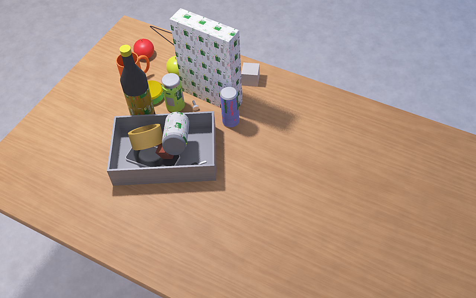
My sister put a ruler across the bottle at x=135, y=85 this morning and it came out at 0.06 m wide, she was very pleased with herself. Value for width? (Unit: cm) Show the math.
Actual size = 6.0 cm (given)
There's nothing to calculate: the width is 6.0 cm.
